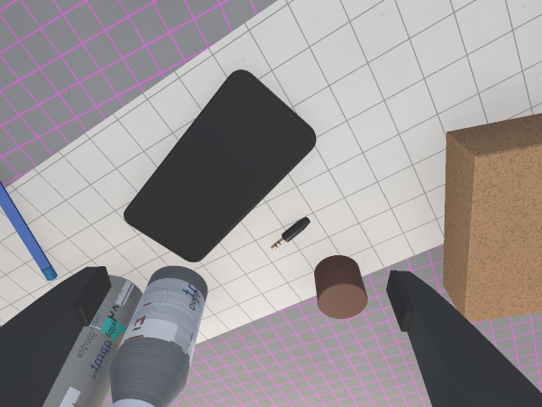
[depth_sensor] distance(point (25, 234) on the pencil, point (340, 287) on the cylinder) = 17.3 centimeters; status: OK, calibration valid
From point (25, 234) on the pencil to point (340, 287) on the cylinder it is 17.3 centimeters.
